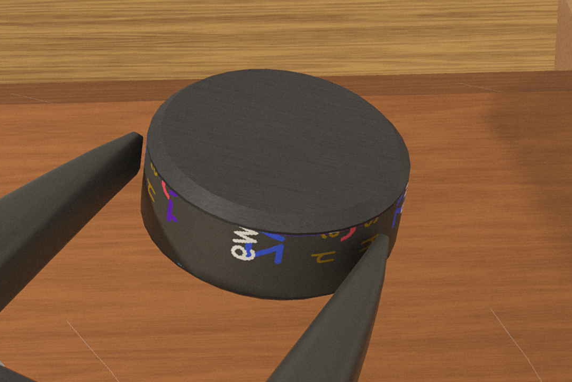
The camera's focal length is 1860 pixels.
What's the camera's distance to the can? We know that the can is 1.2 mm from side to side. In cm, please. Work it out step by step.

1.2 mm can't be right, so I'll go by the picture.
Actual size ~ 8.3 cm
Opposite edges: (145, 161), (402, 208)
Apparent size = sqrt((402 - 145)**2 + (208 - 161)**2) = 261 px
Depth = focal length * actual size / apparent size = 1860 * 8.3 / 261 = 59.1 cm
